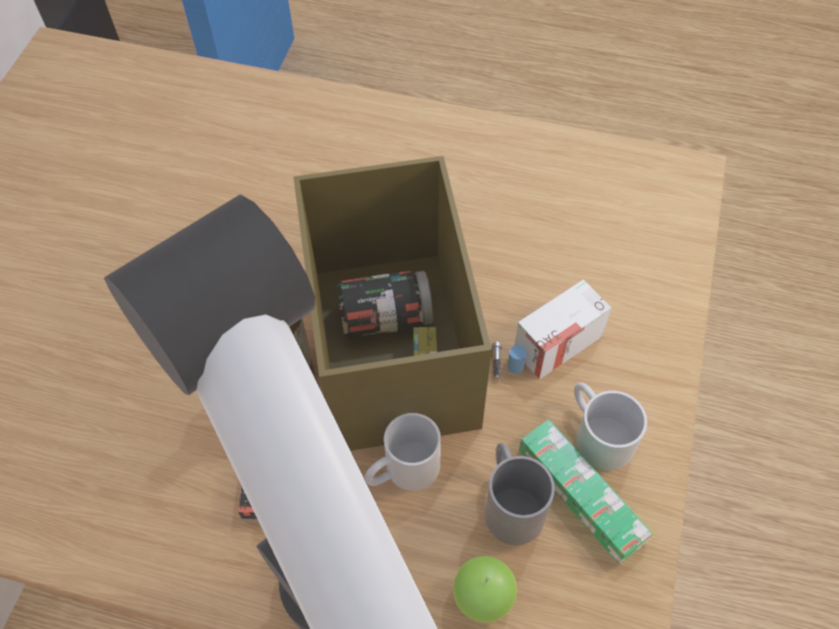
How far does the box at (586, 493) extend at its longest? My estimate is 19.5 centimeters.
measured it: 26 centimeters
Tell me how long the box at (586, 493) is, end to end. 26 centimeters.
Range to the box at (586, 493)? 150.9 centimeters from the camera.
